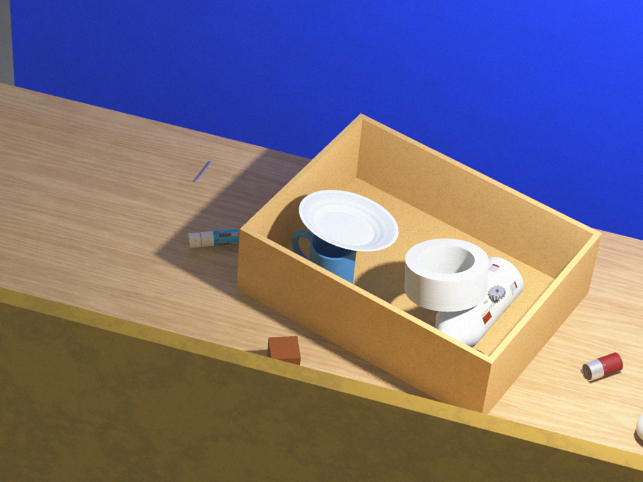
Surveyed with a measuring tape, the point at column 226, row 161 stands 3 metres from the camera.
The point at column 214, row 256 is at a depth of 2.86 metres.
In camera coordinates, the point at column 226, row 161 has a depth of 3 metres.
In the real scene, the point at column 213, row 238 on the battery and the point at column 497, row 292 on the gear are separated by 0.42 metres, point to point.
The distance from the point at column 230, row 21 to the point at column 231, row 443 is 1.28 metres.
